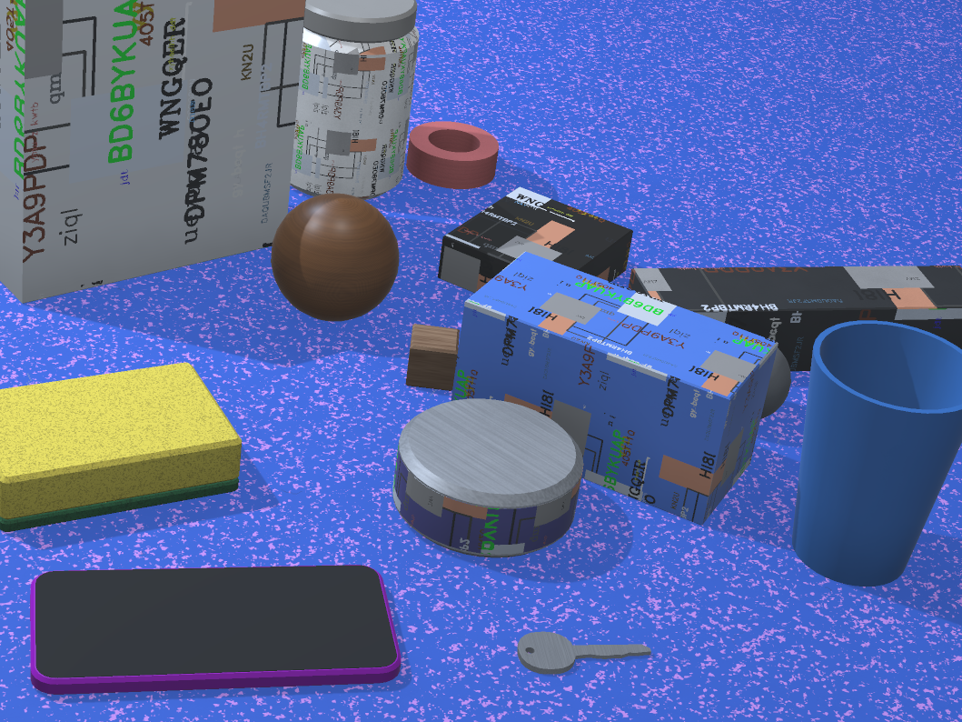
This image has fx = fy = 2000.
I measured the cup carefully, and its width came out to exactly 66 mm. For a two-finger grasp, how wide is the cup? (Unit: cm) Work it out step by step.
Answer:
True size = 6.6 cm (as stated)
There's nothing to calculate: the width is 6.6 cm.
